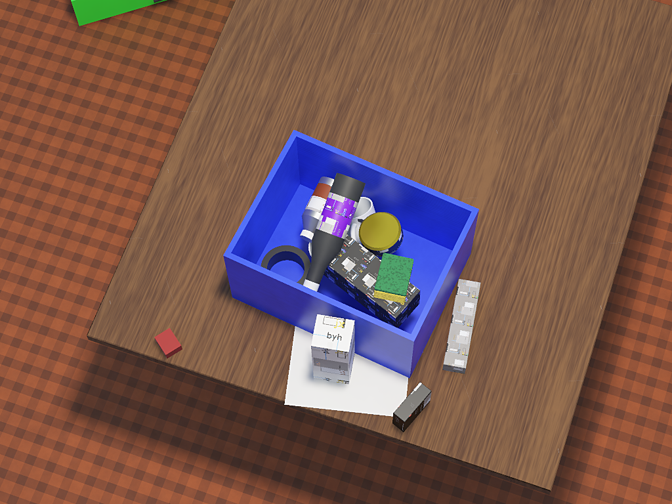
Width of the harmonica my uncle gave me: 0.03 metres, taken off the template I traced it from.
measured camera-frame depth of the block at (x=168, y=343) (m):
2.88
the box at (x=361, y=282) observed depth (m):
2.78
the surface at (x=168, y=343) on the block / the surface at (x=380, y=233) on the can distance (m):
0.48
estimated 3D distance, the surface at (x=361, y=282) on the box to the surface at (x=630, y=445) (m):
1
